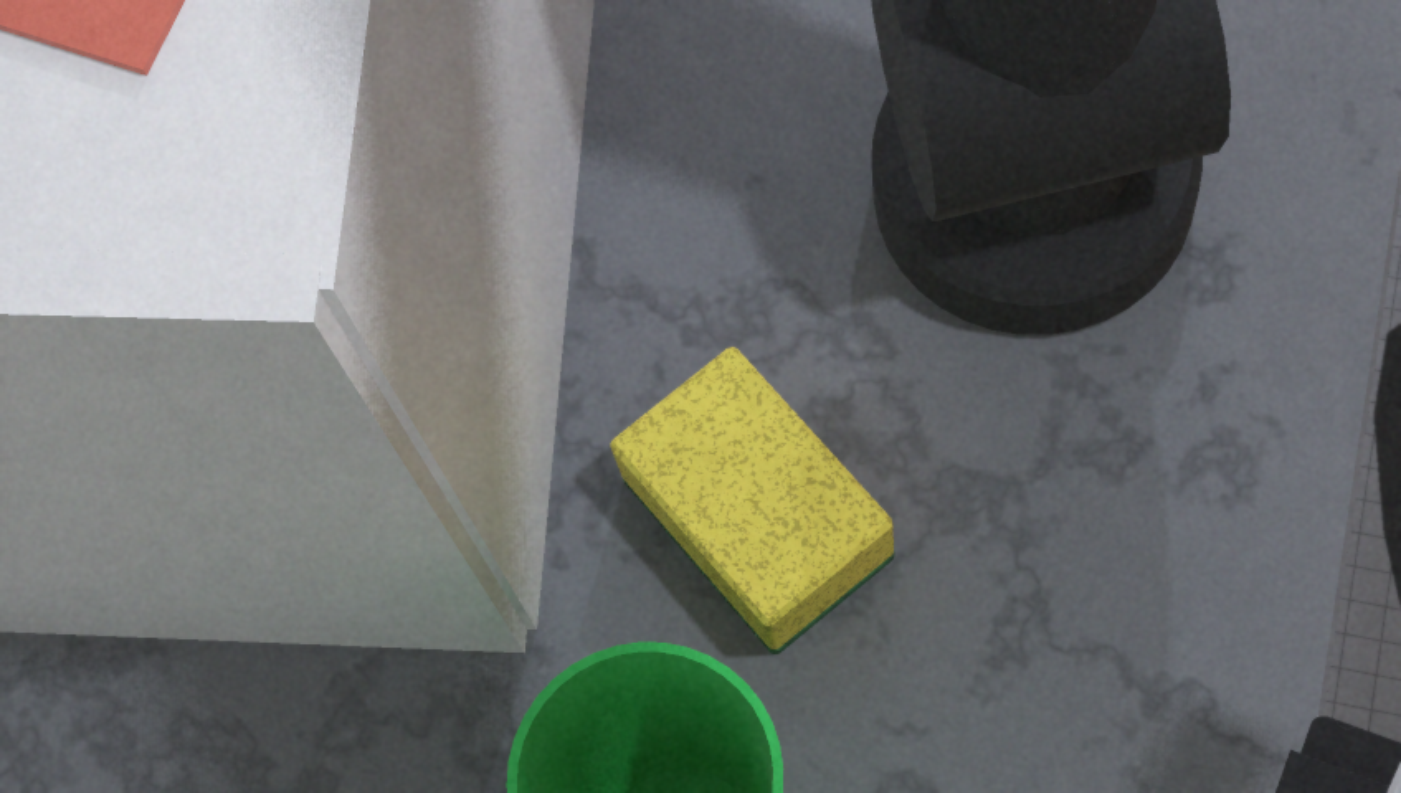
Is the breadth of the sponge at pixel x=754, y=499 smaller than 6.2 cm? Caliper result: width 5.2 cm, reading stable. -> yes
